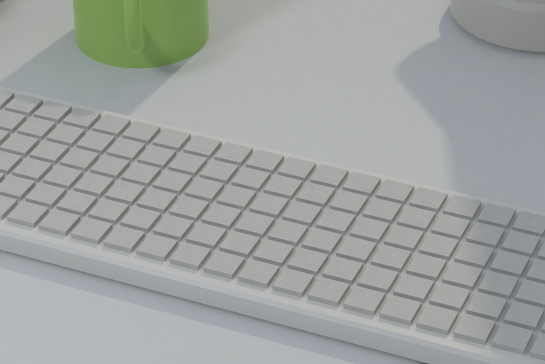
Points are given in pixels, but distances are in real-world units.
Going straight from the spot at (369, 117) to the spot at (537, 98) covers 103 mm.
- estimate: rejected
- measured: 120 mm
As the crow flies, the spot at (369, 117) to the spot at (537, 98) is 120 mm.
